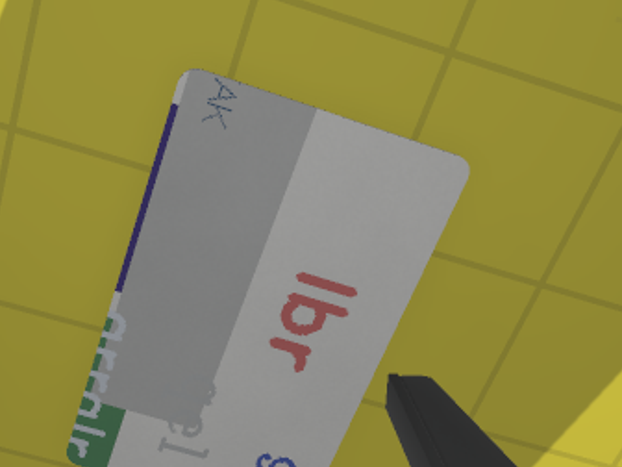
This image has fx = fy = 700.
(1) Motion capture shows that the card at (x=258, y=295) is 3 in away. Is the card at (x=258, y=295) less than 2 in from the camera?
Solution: no
